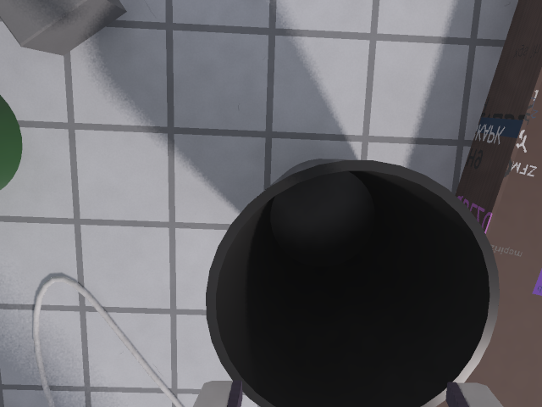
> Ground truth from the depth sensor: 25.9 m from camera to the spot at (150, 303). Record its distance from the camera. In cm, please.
It looks closer to 25.9 centimetres, so I'd double-check that 25.9 m.
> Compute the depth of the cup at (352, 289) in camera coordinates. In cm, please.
21.9 centimetres.
